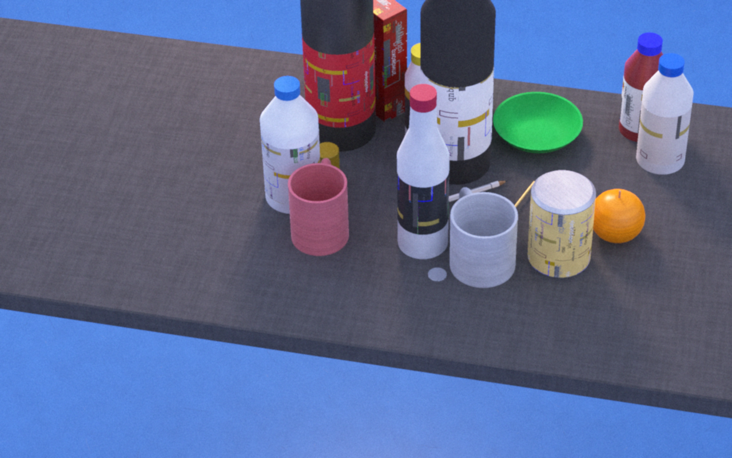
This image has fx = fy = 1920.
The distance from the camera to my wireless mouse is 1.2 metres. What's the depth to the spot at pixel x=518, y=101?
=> The z-distance from the camera to the spot at pixel x=518, y=101 is 2.4 metres.
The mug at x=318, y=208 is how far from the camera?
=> The camera sees the mug at x=318, y=208 at a depth of 2.2 metres.
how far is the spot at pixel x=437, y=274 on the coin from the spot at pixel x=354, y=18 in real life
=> The vector from the spot at pixel x=437, y=274 on the coin to the spot at pixel x=354, y=18 has a length of 0.3 metres.
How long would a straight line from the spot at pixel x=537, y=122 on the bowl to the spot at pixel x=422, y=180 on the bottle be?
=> From the spot at pixel x=537, y=122 on the bowl to the spot at pixel x=422, y=180 on the bottle it is 0.3 metres.
